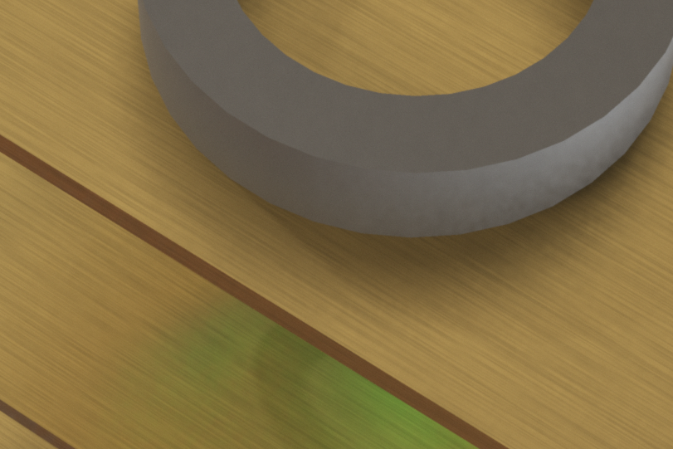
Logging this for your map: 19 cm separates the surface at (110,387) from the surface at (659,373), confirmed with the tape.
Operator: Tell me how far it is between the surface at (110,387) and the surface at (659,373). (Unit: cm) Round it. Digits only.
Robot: 19
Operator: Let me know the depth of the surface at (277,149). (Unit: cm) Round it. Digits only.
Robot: 48
